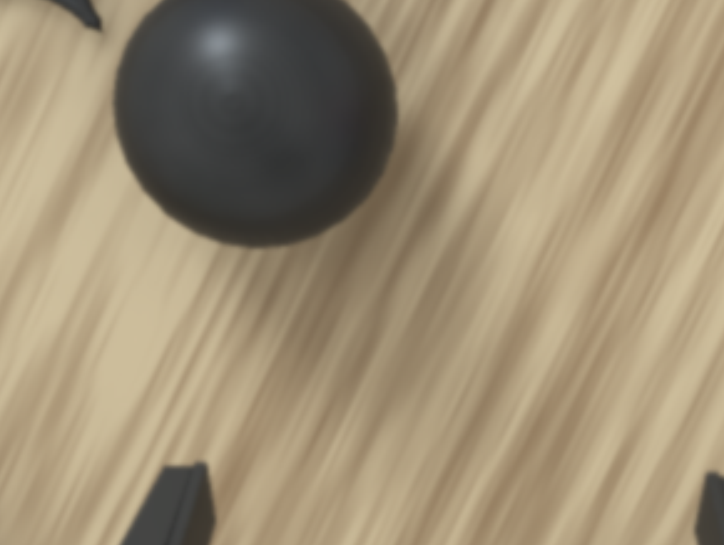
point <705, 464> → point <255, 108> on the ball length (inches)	6
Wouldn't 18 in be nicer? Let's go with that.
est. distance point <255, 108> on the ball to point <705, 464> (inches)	6
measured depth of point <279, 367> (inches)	11
